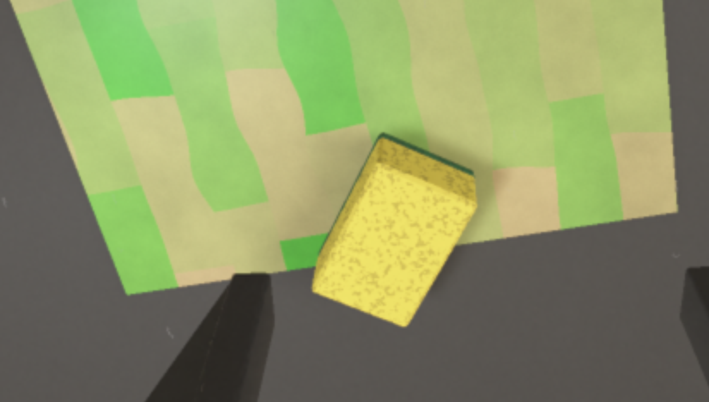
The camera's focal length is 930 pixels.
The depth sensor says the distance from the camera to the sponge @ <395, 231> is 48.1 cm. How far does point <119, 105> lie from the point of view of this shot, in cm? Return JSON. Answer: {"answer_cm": 49.7}
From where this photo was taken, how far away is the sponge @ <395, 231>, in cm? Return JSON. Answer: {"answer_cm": 48.1}
